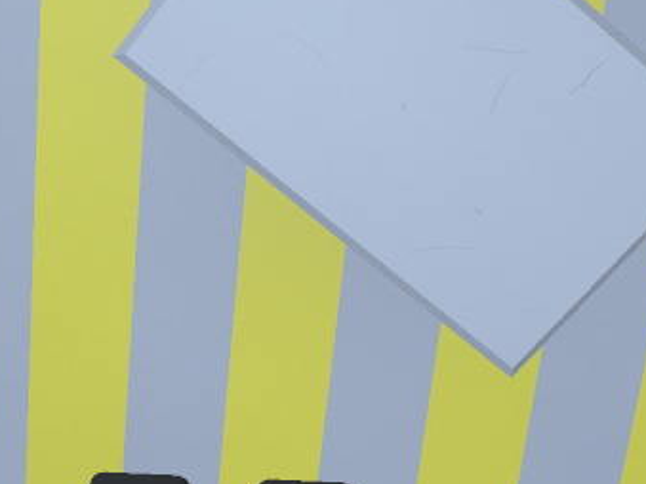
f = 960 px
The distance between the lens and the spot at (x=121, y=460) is 16 cm.
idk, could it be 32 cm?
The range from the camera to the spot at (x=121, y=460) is 16 cm.
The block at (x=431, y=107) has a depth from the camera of 10 cm.
